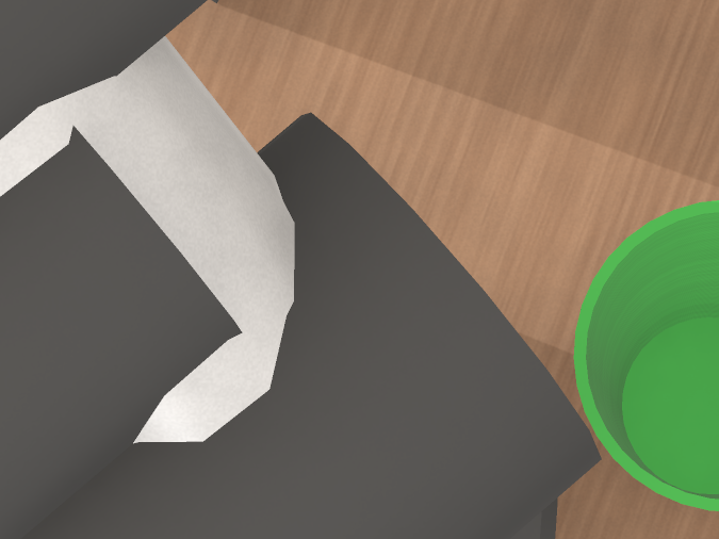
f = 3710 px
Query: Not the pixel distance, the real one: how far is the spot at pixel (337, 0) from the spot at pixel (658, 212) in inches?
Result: The direct distance between the spot at pixel (337, 0) and the spot at pixel (658, 212) works out to 4.2 inches.
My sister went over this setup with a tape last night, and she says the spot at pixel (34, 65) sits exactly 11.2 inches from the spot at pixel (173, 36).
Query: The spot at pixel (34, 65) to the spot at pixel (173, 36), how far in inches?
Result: As the crow flies, the spot at pixel (34, 65) to the spot at pixel (173, 36) is 11.2 inches.
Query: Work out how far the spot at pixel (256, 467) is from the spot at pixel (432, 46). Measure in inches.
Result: As the crow flies, the spot at pixel (256, 467) to the spot at pixel (432, 46) is 10.1 inches.
